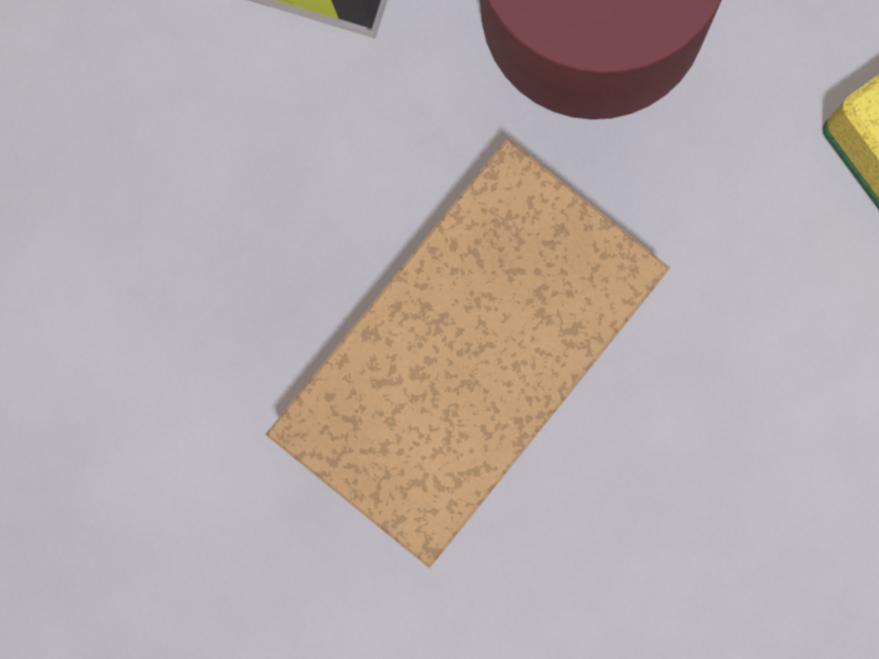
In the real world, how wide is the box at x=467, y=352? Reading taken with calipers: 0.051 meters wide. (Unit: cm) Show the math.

Actual size ~ 5.1 cm (as stated)
Answer: 5.1 cm
